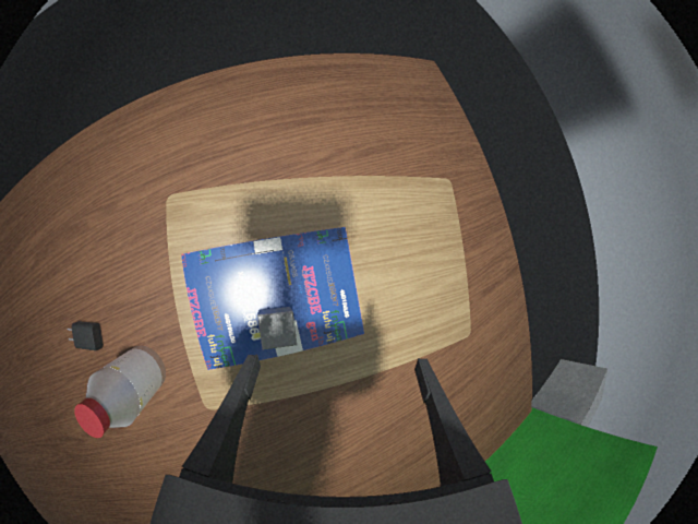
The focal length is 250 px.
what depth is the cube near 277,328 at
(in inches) The camera is separated from the cube near 277,328 by 8.6 inches.
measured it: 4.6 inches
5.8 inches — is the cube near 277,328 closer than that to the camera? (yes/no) yes
